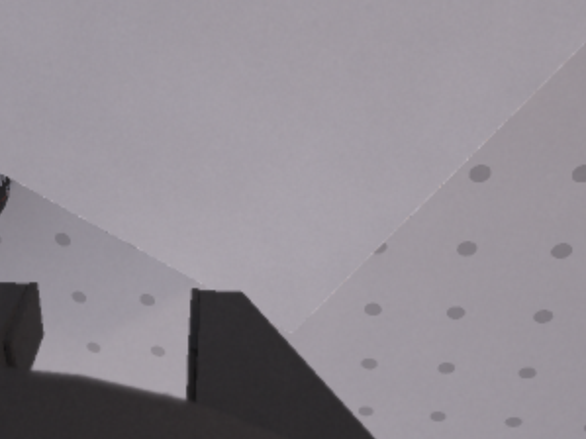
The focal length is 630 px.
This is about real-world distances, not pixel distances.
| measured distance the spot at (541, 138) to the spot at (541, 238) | 0.038 m. |
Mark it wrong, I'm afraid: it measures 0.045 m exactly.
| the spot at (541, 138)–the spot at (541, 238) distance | 0.045 m. |
